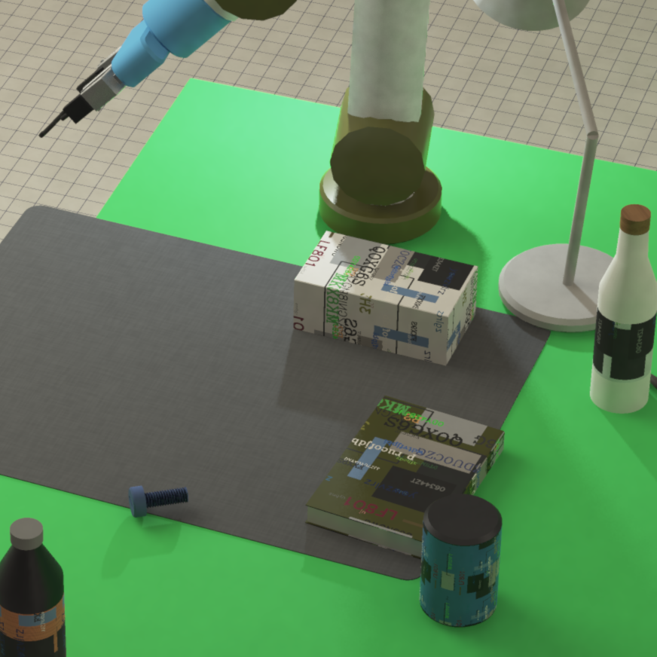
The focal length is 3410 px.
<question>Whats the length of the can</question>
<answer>0.13 m</answer>
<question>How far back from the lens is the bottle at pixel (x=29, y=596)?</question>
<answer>3.07 m</answer>
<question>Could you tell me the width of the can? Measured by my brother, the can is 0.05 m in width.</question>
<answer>0.05 m</answer>
